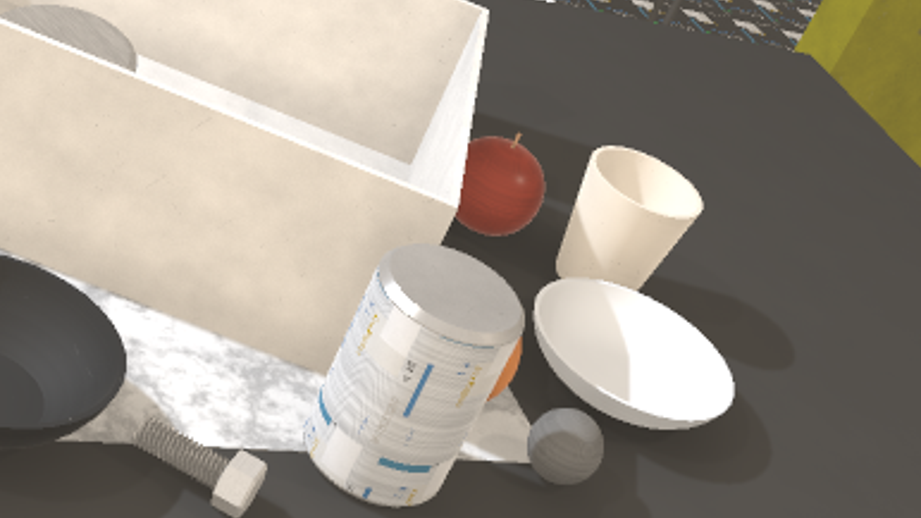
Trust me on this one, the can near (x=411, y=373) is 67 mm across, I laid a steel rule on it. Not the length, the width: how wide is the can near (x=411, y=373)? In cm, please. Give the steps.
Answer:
True span = 6.7 cm (as stated)
There's nothing to calculate: the width is 6.7 cm.
